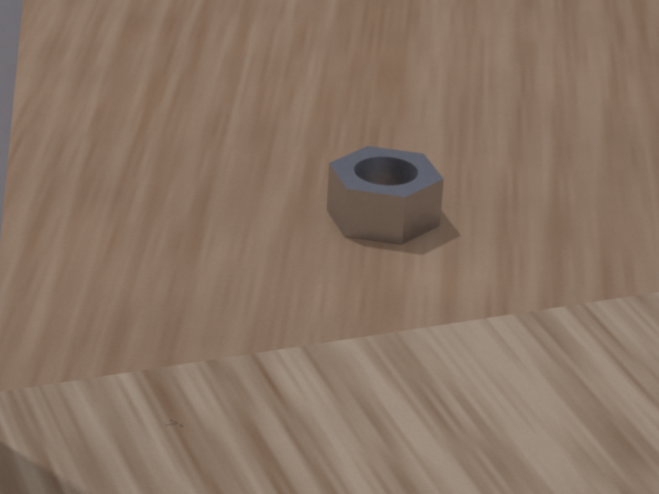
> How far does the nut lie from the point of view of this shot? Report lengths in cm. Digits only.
53.6
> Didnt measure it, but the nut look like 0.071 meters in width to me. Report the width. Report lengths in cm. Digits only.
2.9
